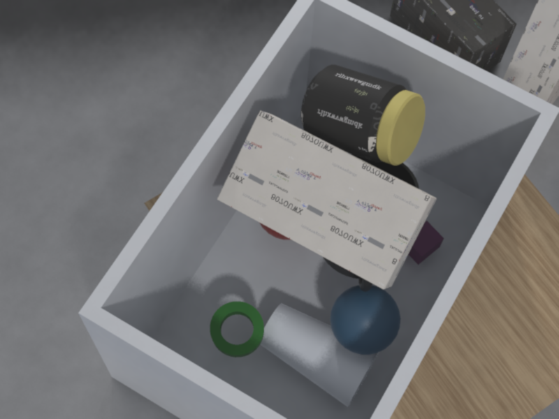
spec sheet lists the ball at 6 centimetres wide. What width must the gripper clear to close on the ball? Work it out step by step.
Real size = 6.0 cm (as stated)
There's nothing to calculate: the width is 6.0 cm.
